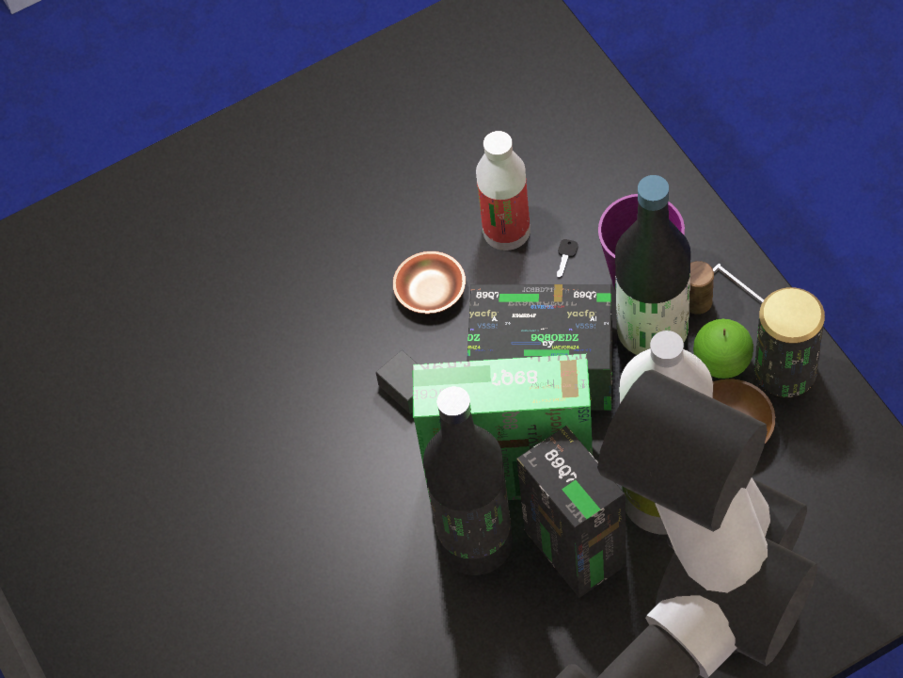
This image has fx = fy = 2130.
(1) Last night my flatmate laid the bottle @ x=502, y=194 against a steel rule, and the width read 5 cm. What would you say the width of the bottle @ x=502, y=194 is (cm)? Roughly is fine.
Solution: 5 cm.
